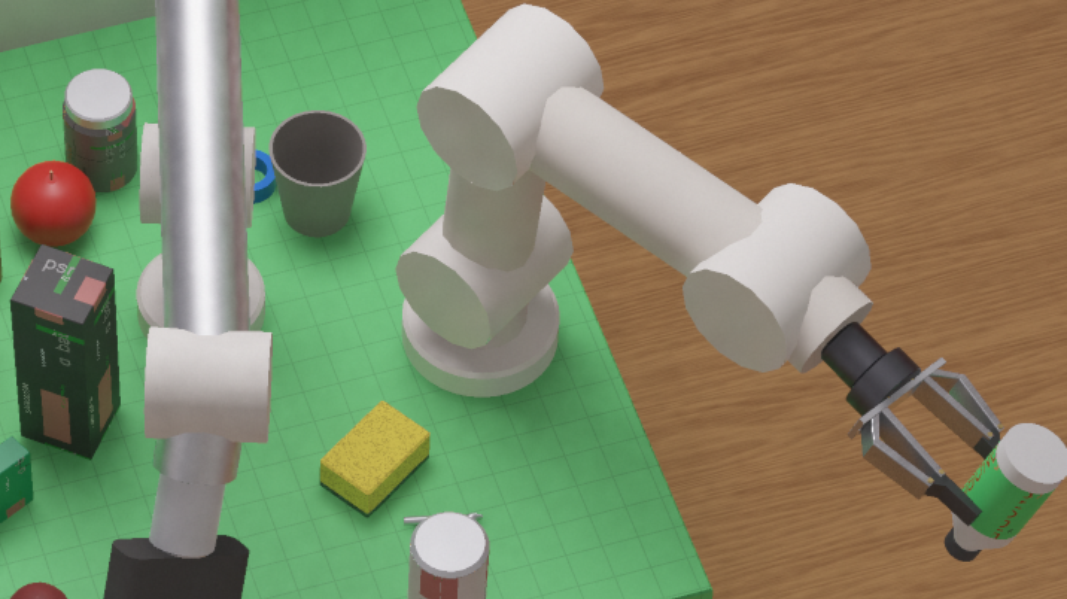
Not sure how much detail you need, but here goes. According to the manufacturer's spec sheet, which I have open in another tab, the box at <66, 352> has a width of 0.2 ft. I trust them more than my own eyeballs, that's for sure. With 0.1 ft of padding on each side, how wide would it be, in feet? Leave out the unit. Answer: 0.4
